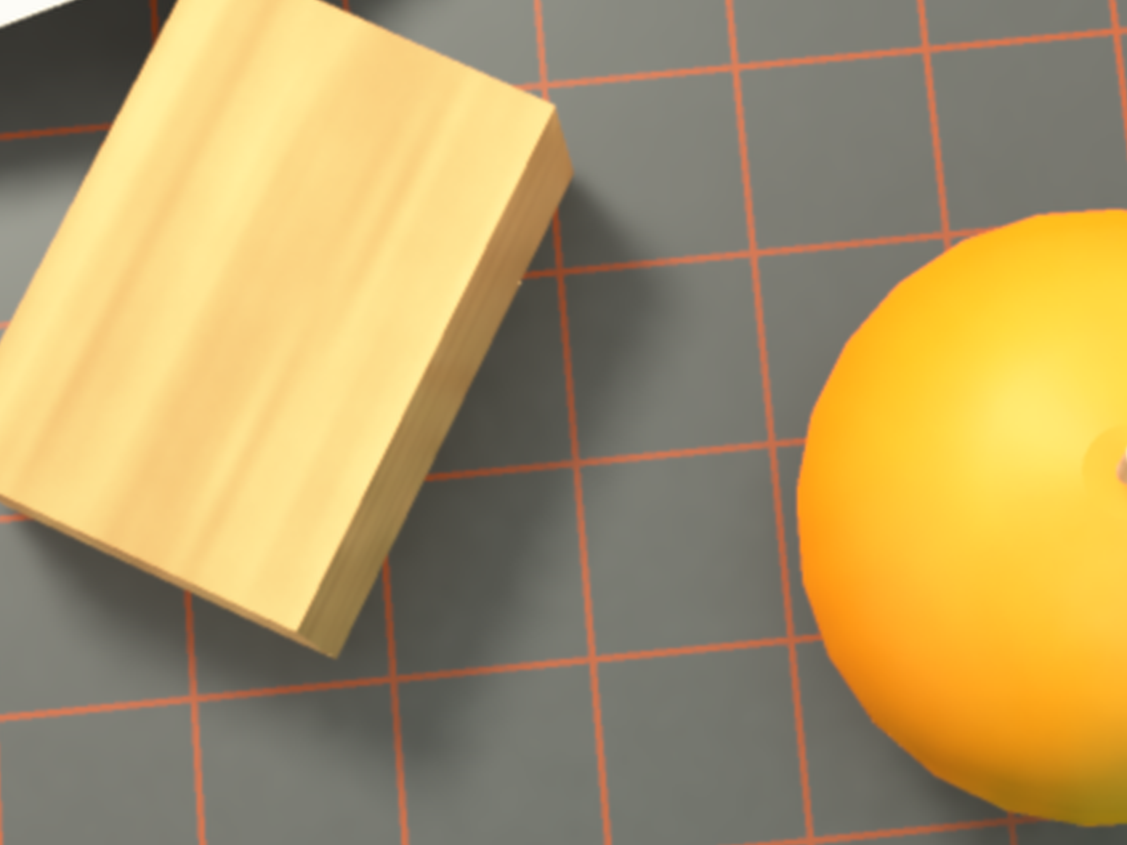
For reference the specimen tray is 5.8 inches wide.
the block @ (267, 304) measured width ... 1.8 inches.
